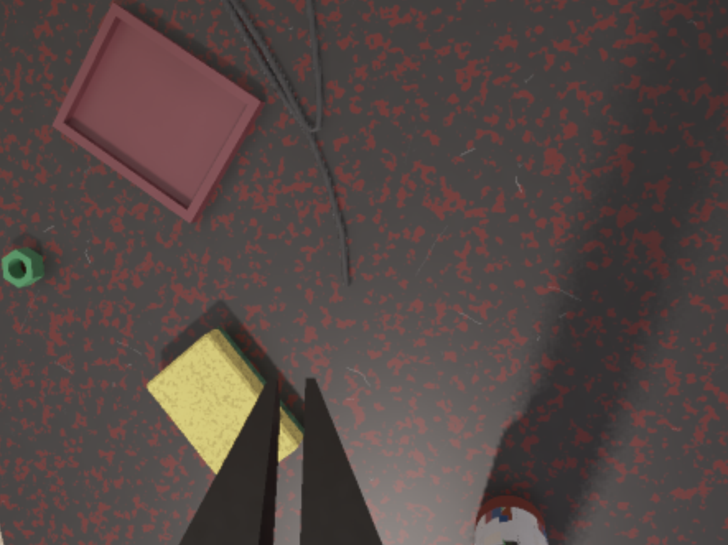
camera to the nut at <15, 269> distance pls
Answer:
48 cm or so.
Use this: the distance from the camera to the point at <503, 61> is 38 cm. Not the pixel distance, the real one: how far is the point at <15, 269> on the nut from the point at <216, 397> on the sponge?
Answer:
18 cm
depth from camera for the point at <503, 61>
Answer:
It's 38 cm.
